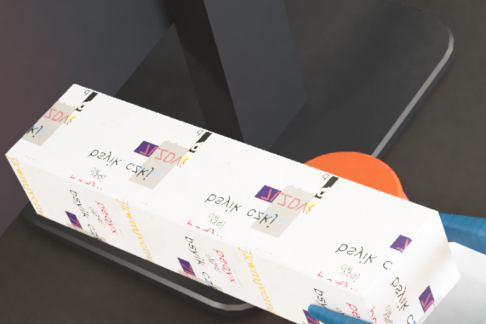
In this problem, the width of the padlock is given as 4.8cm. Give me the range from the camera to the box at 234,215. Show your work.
Physical size ≈ 5.5 cm
Endpoints: (204, 283), (260, 150)
Size in pixels = √((260 - 204)² + (283 - 150)²) = 144 px
Focal length ≈ 2030 px
Depth = focal length · physical size / size in pixels = 2030 · 5.5 / 144 = 77.5 cm
